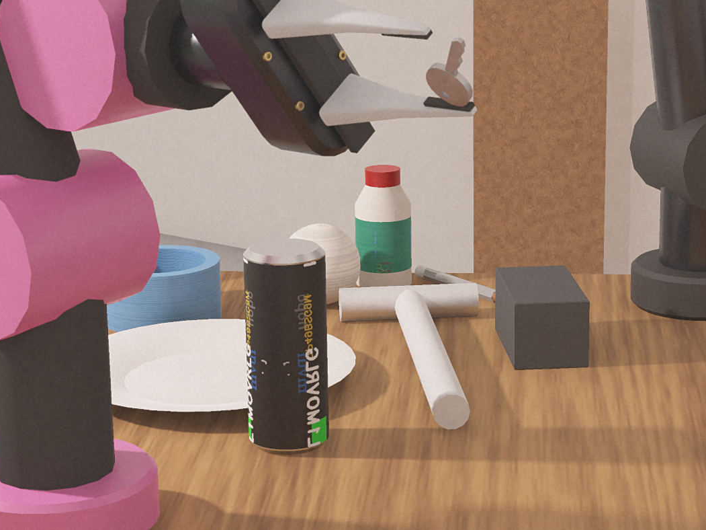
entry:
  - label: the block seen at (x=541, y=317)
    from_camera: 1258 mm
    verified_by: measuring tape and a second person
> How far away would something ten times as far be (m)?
12.58 metres
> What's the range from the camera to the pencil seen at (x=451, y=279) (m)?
1.453 metres
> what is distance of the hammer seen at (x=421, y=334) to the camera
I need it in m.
1.271 metres
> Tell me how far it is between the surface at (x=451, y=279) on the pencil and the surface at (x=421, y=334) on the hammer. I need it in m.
0.187 metres
